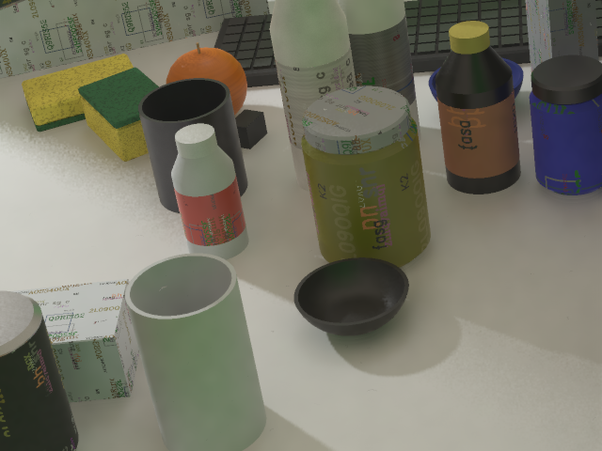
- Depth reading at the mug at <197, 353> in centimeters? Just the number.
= 93.7
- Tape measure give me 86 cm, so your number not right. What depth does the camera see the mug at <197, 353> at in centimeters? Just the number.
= 86
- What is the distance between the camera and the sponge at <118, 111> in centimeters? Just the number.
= 122
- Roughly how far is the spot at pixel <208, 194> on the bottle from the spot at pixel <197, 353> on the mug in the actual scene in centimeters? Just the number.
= 21.3
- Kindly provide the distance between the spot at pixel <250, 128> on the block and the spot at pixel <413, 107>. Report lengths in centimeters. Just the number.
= 13.3
